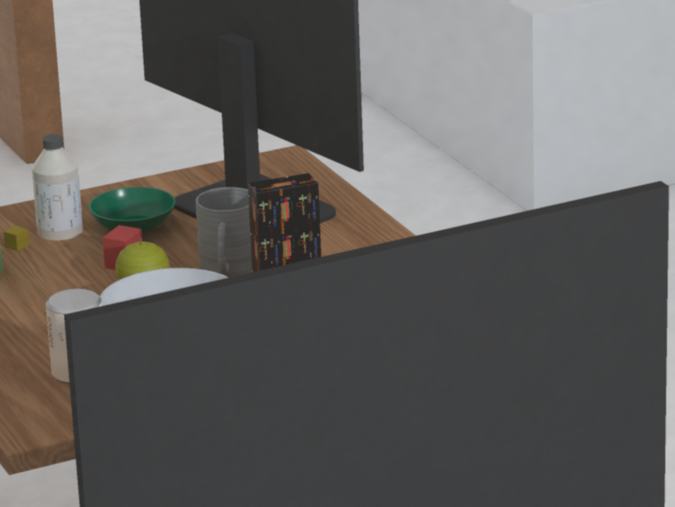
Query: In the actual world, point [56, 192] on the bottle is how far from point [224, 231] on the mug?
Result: Approximately 32 cm
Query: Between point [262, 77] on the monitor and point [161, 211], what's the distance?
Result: Approximately 27 cm
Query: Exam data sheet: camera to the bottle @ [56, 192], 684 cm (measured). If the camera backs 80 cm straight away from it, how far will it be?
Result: 764 cm
